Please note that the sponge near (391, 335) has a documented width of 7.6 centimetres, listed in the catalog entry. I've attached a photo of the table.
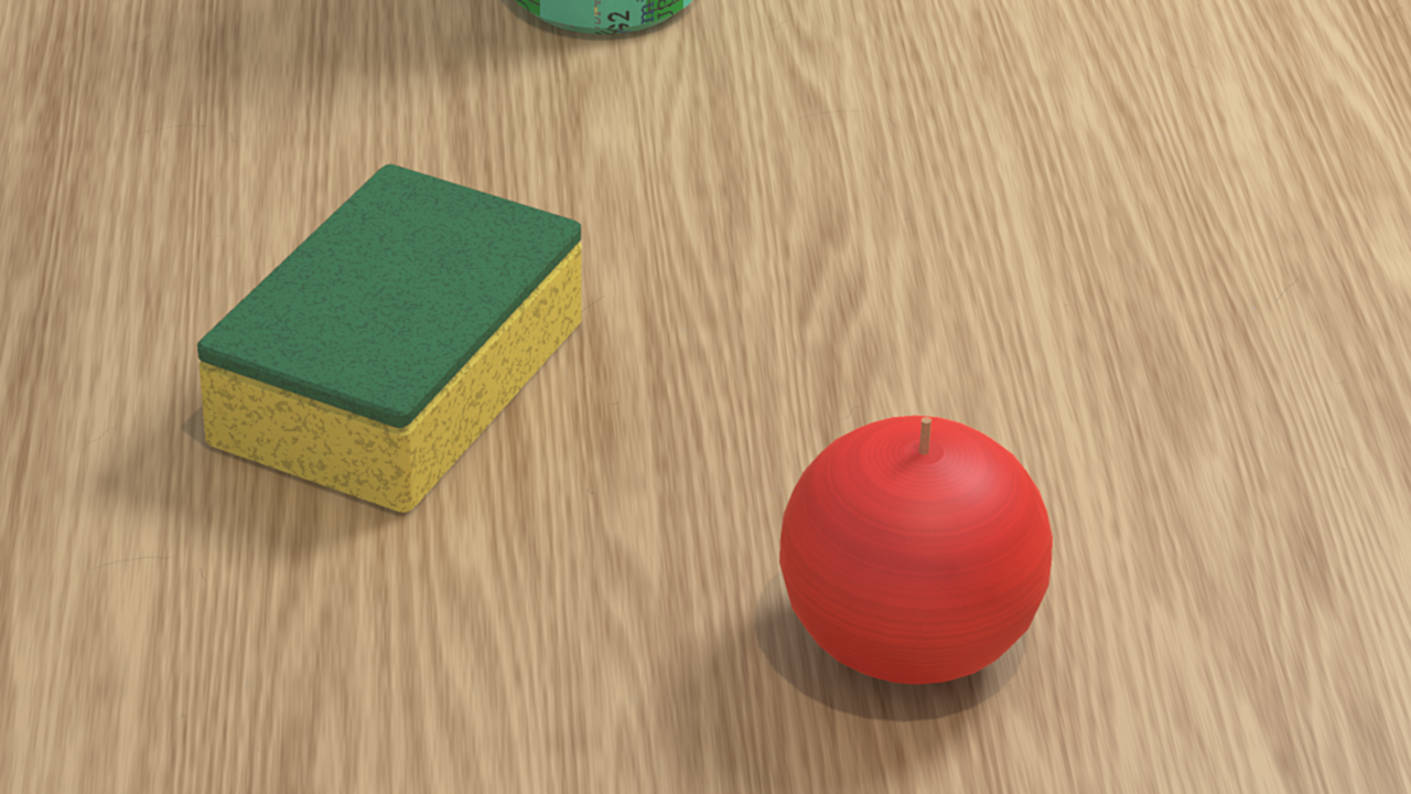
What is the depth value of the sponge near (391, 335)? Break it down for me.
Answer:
Physical span = 7.6 cm, as given
Opposite edges: (298, 247), (491, 421)
Span in pixels = √((491 − 298)² + (421 − 247)²) = 260 px
Focal length ≈ 3240 px
Distance = focal length × physical span / span in pixels = 3240 × 7.6 / 260 = 94.7 cm
